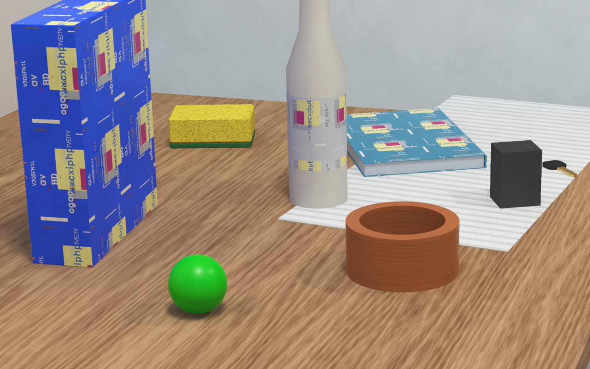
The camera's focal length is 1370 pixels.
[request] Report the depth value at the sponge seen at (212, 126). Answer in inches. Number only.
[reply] 62.6
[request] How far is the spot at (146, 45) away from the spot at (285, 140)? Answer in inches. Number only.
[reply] 12.4
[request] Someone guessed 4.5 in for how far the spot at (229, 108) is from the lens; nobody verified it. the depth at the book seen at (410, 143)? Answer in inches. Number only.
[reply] 60.6
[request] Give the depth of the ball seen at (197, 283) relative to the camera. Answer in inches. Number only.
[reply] 43.9
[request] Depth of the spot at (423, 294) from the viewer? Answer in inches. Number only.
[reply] 46
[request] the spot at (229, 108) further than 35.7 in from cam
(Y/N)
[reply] Y.
